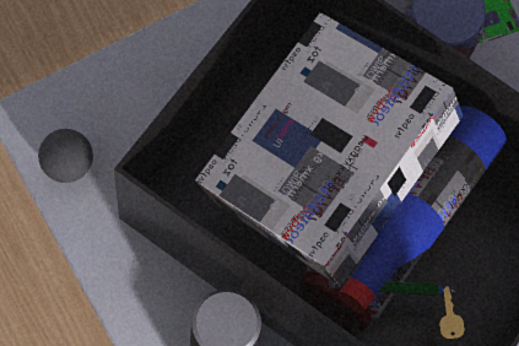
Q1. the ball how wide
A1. Something like 0.05 meters.

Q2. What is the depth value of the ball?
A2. Estimated at 1.49 meters.

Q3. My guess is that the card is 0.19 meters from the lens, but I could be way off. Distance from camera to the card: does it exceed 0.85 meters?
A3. yes

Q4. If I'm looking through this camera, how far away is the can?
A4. Estimated at 1.38 meters.

